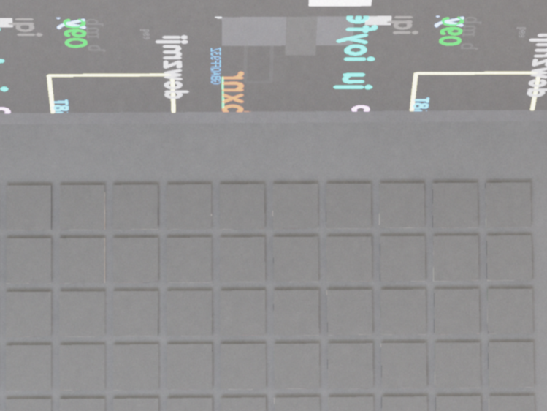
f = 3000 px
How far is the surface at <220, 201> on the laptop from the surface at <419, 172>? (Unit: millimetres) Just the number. 72
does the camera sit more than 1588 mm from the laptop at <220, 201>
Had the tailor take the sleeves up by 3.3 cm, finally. no
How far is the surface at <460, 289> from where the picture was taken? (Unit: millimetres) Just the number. 1067
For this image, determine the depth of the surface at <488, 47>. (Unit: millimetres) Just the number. 1028
